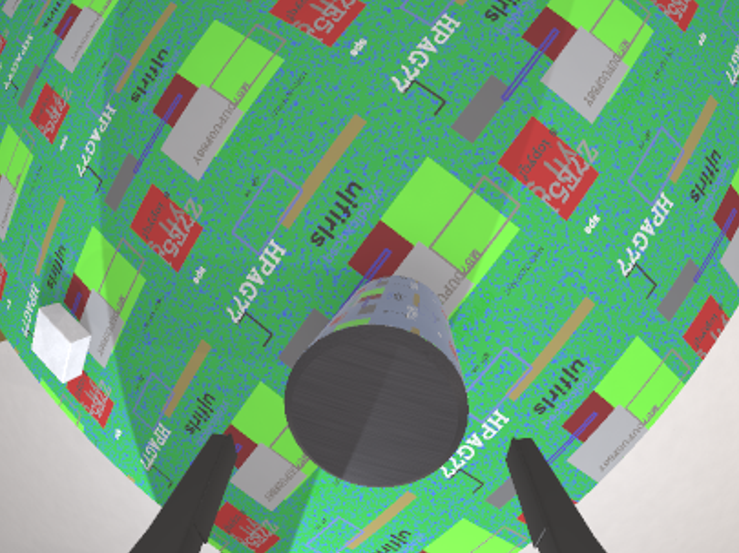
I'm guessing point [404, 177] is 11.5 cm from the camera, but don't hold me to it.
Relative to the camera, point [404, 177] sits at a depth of 23.7 cm.
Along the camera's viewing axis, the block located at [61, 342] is 26.1 cm out.
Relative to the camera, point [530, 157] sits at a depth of 22.5 cm.
